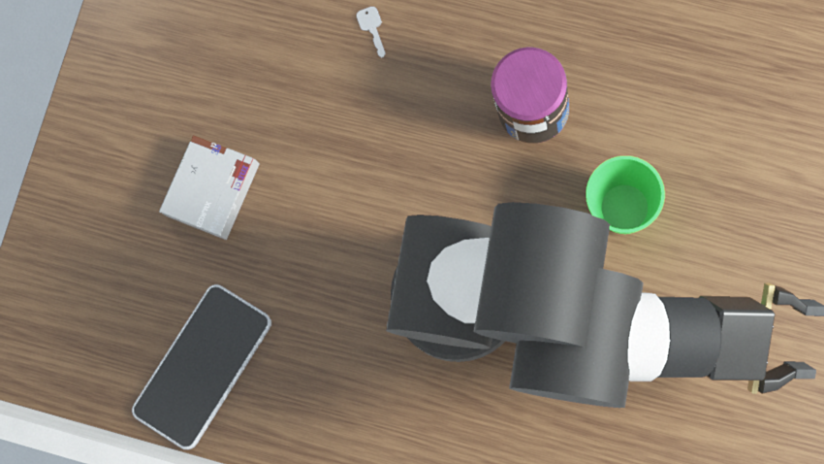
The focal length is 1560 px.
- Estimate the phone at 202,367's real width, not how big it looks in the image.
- 0.08 meters.
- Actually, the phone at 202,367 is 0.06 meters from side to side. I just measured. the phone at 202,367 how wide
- 0.06 meters.
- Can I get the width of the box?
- 0.06 meters.
